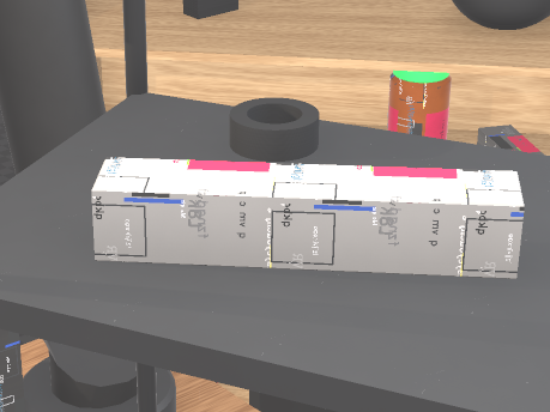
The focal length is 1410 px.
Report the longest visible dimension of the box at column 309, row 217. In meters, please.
0.201
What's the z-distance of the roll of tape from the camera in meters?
0.784
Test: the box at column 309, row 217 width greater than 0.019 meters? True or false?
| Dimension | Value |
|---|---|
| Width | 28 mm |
true
